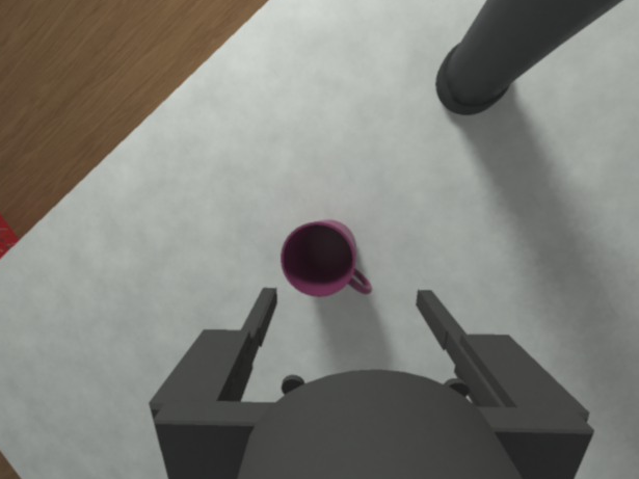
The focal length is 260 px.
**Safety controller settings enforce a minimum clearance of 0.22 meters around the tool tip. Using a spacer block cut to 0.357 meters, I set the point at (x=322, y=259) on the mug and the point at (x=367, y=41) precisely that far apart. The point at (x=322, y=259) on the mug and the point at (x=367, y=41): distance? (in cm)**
35.7 cm

